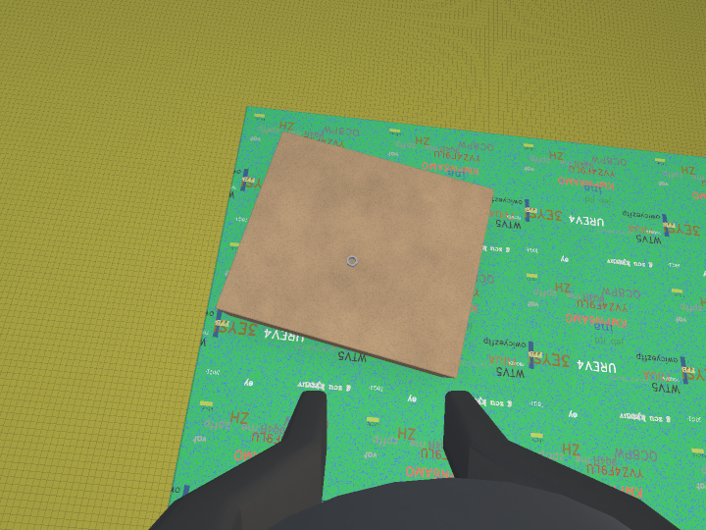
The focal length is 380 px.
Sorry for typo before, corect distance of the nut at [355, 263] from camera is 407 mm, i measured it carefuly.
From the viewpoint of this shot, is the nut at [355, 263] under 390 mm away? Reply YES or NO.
NO.
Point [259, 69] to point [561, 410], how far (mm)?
About 1529 mm.
